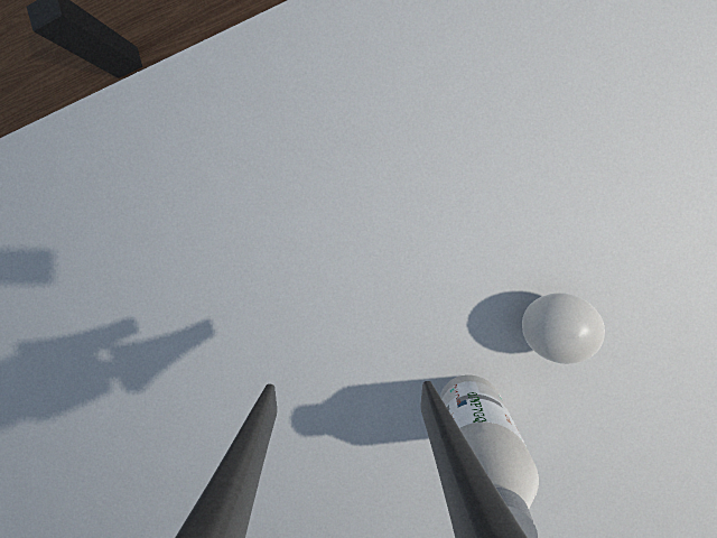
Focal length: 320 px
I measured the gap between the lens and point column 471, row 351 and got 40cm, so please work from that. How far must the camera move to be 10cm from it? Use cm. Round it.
It works out to 30cm.
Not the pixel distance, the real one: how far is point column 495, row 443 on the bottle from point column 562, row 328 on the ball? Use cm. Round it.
I get 13cm.
